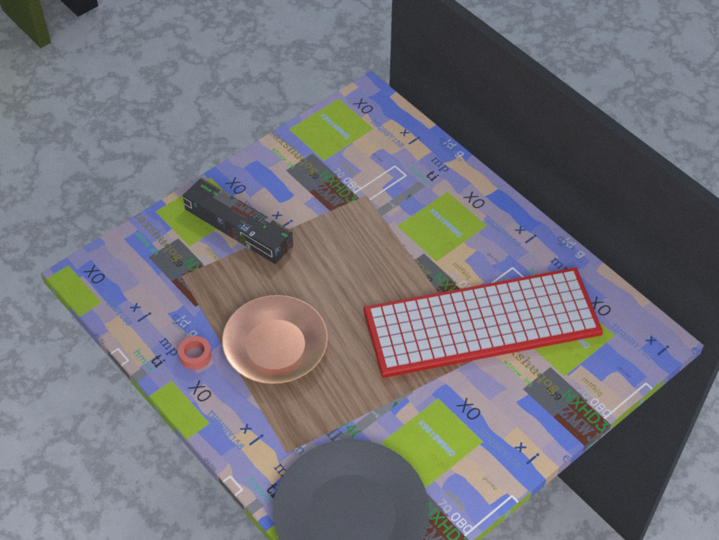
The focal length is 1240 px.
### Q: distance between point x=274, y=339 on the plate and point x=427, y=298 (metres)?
0.25

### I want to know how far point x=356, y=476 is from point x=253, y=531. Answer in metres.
0.94

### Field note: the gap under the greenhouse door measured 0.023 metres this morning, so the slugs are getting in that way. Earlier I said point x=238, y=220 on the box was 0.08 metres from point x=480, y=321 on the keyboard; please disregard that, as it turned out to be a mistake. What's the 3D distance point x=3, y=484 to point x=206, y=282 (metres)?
1.01

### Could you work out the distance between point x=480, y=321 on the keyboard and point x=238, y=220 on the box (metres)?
0.43

